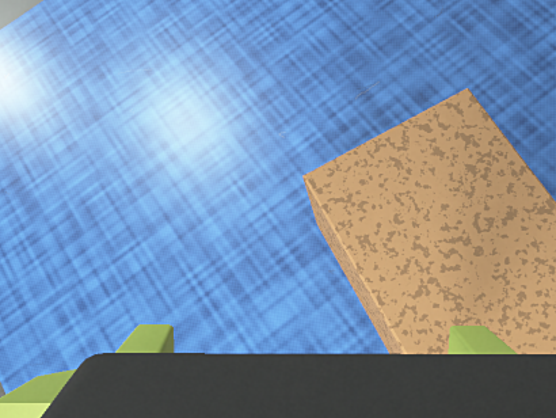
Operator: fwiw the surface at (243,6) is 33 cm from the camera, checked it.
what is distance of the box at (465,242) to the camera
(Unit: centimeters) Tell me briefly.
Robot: 19.2 cm.
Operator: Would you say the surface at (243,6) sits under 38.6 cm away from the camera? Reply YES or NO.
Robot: YES
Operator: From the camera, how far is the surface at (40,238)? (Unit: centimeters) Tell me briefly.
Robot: The camera is 30.3 cm from the surface at (40,238).
